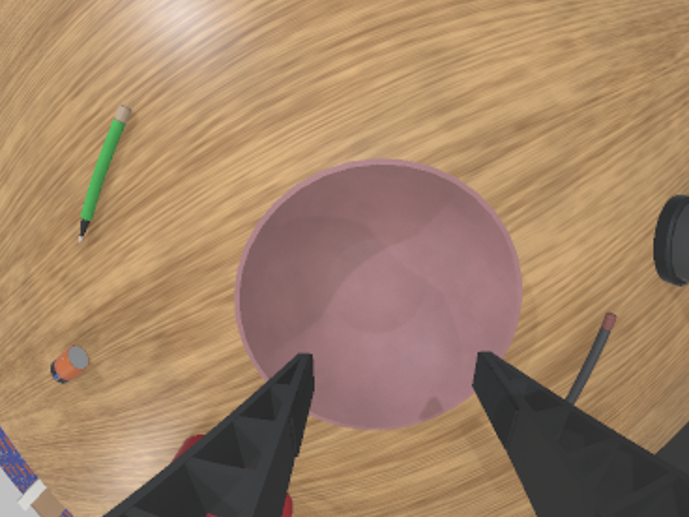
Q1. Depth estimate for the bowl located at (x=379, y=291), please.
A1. 21.8 cm.

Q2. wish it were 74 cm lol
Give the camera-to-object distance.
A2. 21.8 cm.

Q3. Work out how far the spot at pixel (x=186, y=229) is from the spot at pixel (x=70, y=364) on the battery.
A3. 18.8 cm.

